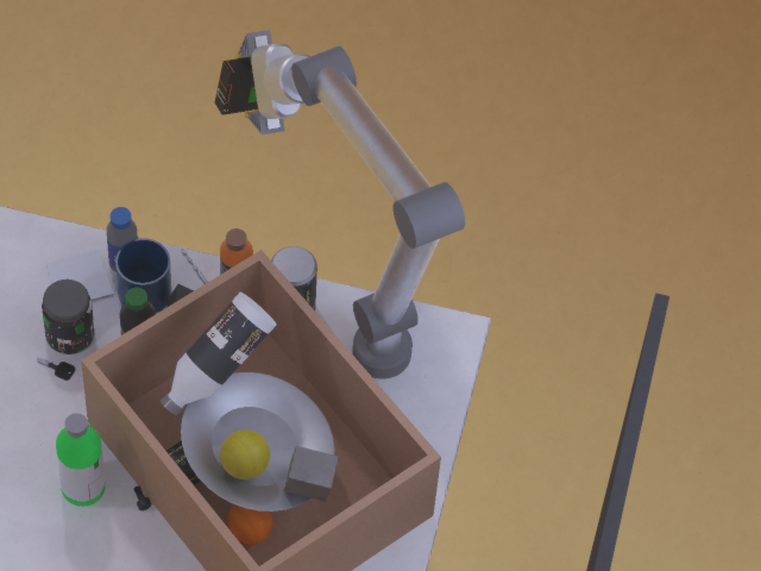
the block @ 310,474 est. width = 0.06 meters.
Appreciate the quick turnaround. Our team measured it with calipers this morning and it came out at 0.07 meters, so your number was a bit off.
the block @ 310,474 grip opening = 0.07 meters.
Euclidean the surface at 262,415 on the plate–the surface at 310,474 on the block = 0.17 meters.
